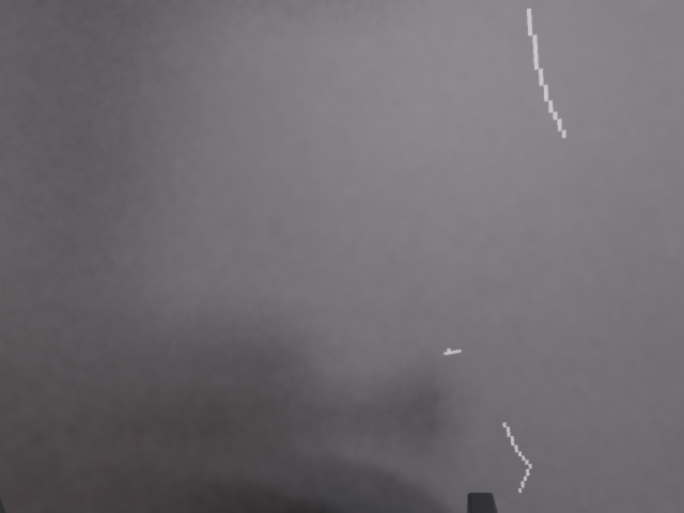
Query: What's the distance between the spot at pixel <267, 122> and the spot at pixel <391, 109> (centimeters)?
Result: 2.3
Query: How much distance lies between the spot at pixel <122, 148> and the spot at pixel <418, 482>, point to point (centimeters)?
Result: 10.4
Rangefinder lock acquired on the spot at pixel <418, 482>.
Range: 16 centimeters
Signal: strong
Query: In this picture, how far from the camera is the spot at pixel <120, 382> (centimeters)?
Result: 14.5
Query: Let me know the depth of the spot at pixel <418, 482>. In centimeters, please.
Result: 16
